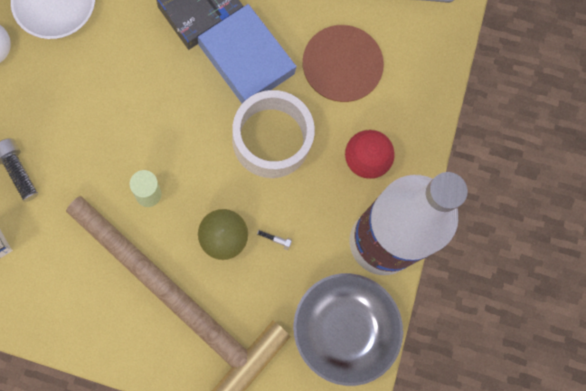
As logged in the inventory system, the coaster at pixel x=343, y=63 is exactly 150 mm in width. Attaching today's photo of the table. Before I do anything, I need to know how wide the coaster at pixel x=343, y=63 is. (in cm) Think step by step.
Actual size: about 15.0 cm (given)
There's nothing to calculate: the width is 15.0 cm.
